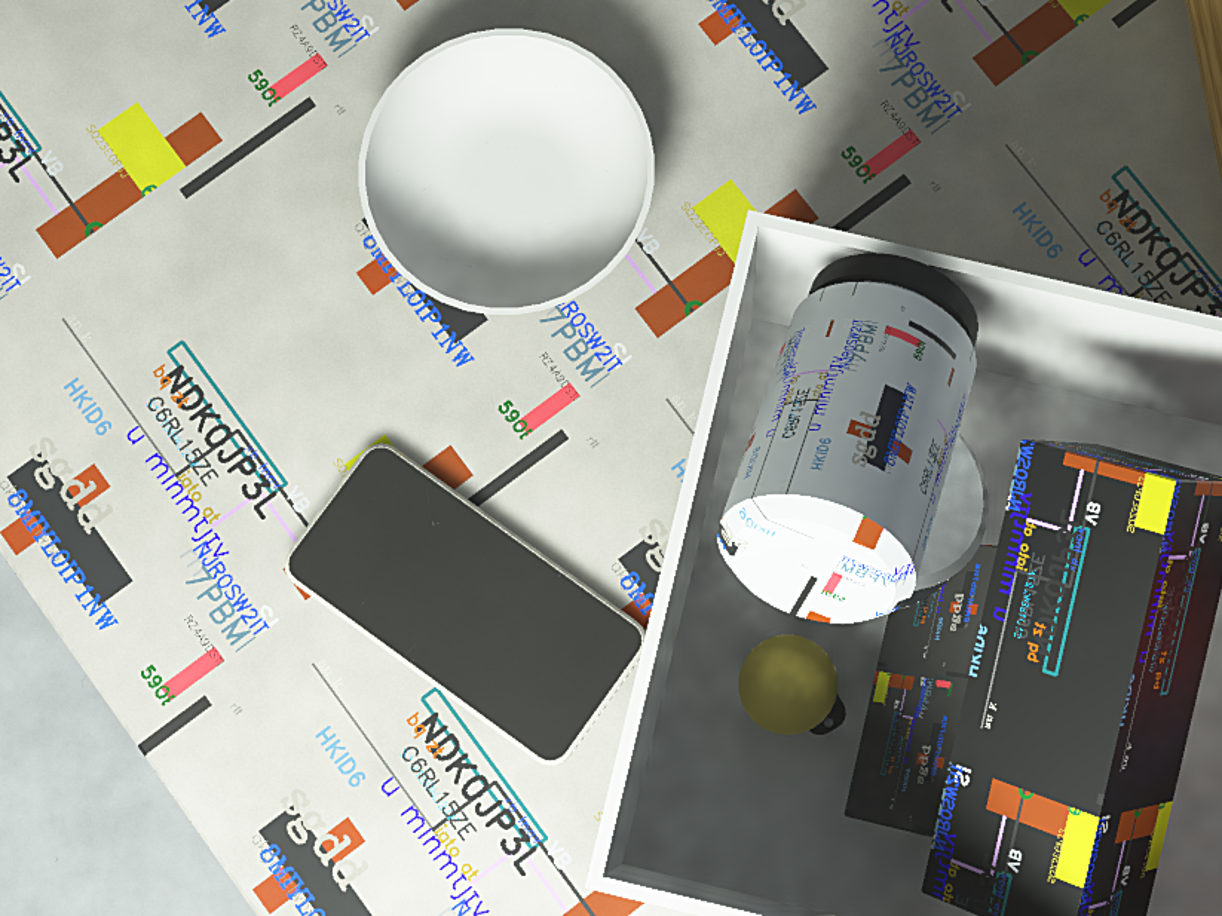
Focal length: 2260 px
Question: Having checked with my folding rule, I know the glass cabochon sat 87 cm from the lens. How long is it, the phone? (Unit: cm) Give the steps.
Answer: Distance ≈ 99.9 cm
Opposite edges: (327, 501), (605, 704)
Size in the image = √((605 - 327)² + (704 - 501)²) = 344 px
Actual size = distance × size in the image / focal length = 99.9 × 344 / 2260 = 15.2 cm
